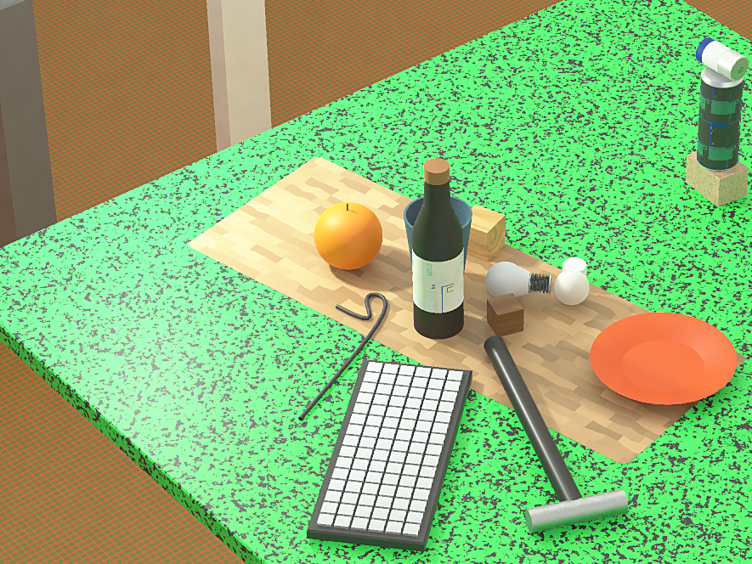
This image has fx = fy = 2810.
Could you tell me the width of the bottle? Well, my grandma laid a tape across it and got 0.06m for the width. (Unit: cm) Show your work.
Real size ≈ 6.0 cm (as stated)
Answer: 6.0 cm
